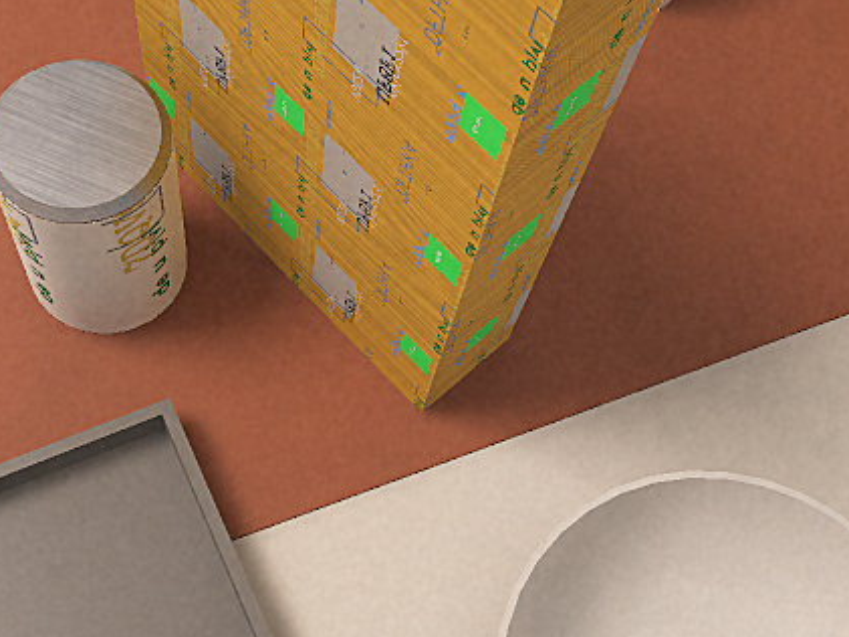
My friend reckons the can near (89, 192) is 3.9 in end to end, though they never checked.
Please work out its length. About 4.8 in, I think.
